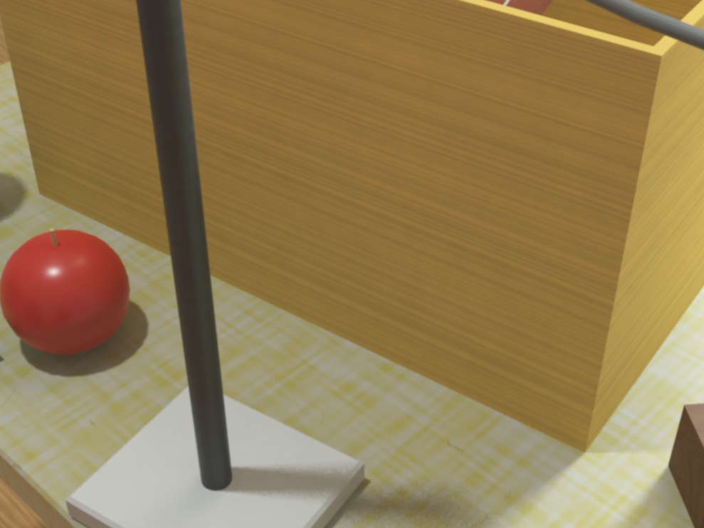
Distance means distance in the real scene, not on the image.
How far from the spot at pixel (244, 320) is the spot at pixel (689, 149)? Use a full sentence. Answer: The spot at pixel (689, 149) and the spot at pixel (244, 320) are 265 mm apart.
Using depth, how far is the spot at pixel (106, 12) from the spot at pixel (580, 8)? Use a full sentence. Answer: The Euclidean distance from the spot at pixel (106, 12) to the spot at pixel (580, 8) measures 338 mm.
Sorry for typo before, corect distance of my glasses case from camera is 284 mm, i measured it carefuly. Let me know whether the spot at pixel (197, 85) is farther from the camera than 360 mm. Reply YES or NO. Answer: YES.
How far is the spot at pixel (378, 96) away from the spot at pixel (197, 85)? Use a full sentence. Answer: The distance from the spot at pixel (378, 96) to the spot at pixel (197, 85) is 119 mm.
